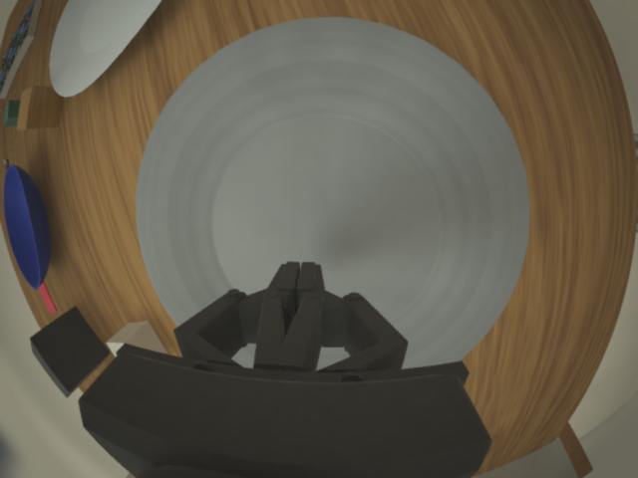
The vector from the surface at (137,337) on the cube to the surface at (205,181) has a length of 0.163m.
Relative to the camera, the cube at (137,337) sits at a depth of 0.177m.
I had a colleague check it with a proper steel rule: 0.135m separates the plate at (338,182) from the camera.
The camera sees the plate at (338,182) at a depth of 0.135m.
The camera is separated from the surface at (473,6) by 0.09m.
